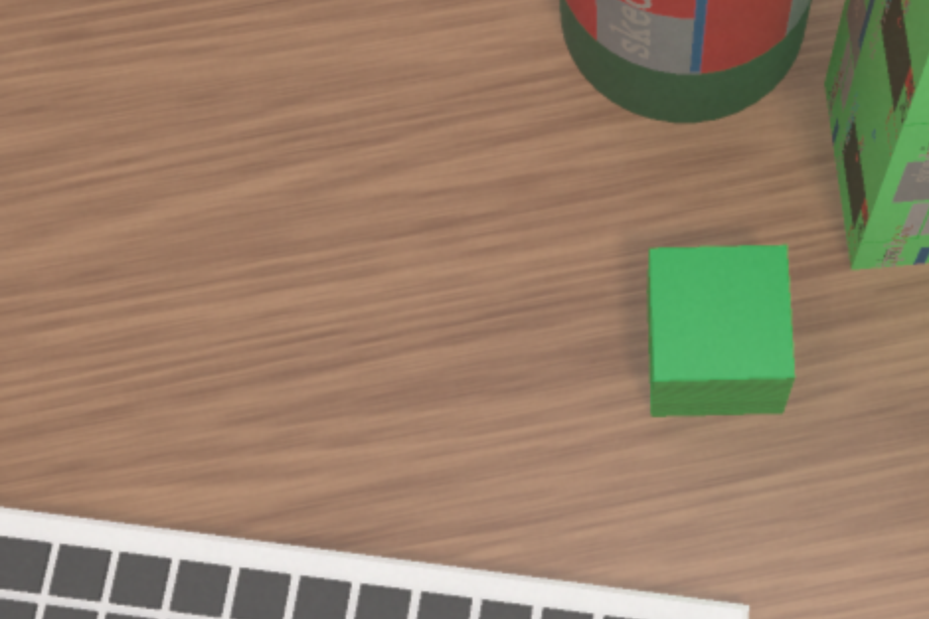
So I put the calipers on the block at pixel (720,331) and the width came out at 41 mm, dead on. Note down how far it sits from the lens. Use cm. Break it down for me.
Physical span = 4.1 cm (given)
Endpoints: (650, 332), (792, 328)
Apparent span = sqrt((792 - 650)**2 + (332 - 328)**2) = 142 px
Focal length ~ 1830 px
Depth = focal length * physical span / apparent span = 1830 * 4.1 / 142 = 52.8 cm
